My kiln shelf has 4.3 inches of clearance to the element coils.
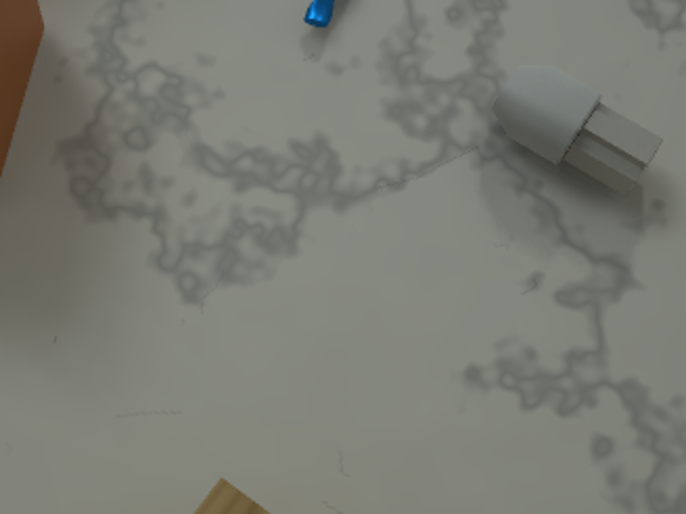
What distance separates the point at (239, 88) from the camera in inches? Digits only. 9.8
